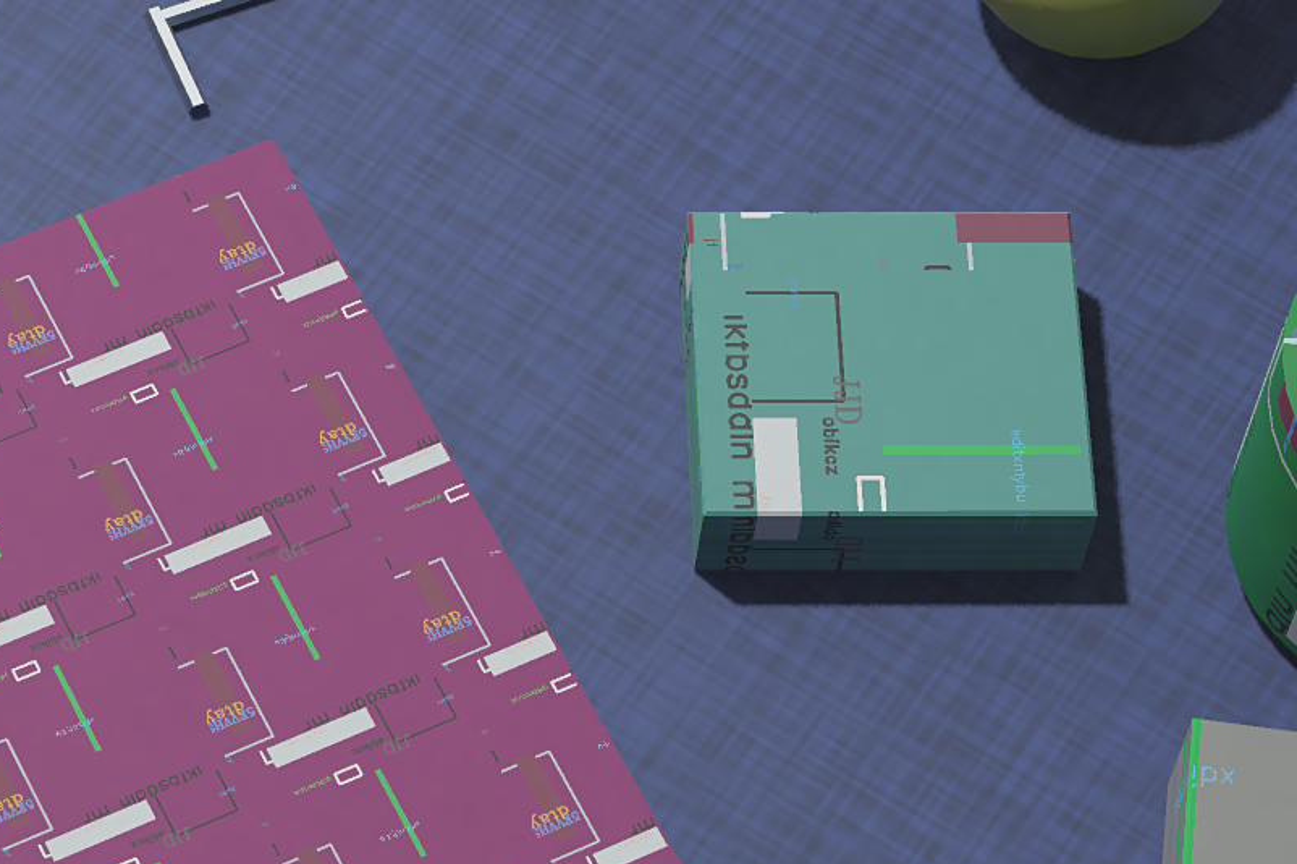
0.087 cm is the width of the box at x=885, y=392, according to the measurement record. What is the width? That 0.087 cm doesn't fit this picture. I'd estimate 0.087 metres.
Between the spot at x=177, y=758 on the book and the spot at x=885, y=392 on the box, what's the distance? 0.178 metres
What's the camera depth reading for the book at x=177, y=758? 1.074 metres
